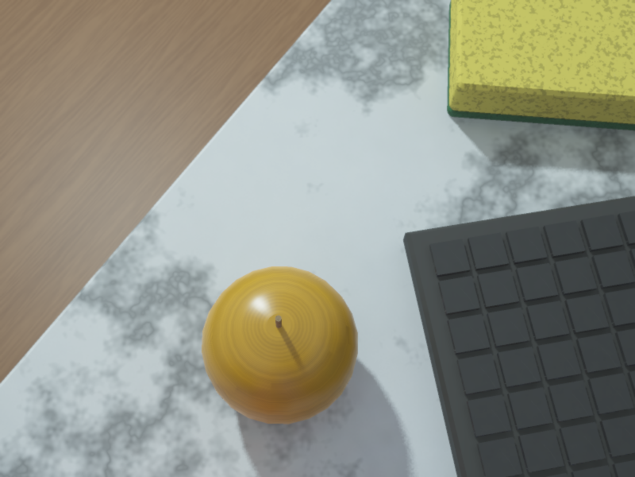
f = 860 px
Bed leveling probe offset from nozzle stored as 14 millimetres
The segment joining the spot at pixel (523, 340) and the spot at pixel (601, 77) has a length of 140 millimetres.
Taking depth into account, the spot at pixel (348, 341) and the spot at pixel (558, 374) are 103 millimetres apart.
